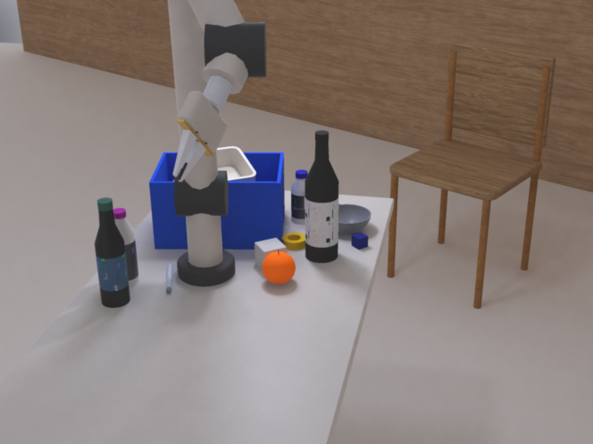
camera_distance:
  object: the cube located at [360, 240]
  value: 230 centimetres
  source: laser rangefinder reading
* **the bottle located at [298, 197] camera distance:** 242 centimetres
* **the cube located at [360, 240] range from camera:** 230 centimetres
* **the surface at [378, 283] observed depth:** 379 centimetres
